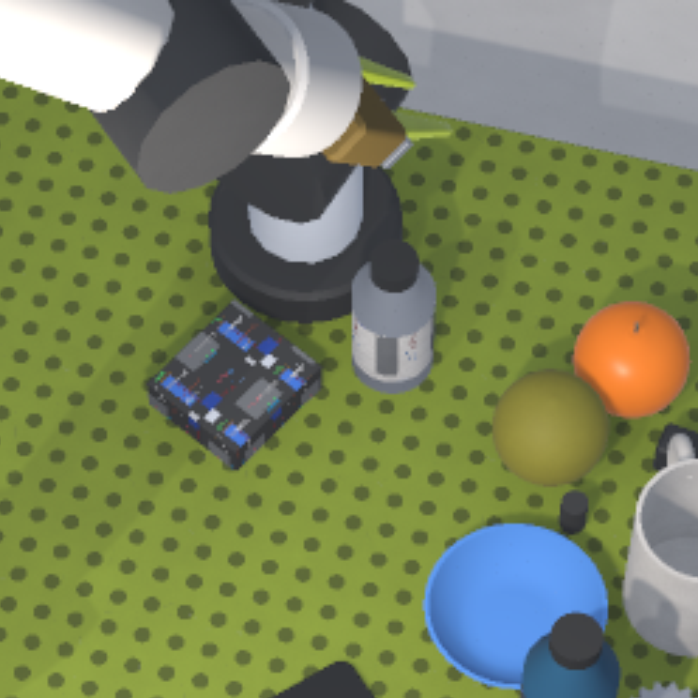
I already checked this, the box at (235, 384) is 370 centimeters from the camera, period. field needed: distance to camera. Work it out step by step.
Distance ~ 370.0 cm (from the question)
Answer: 370.0 cm
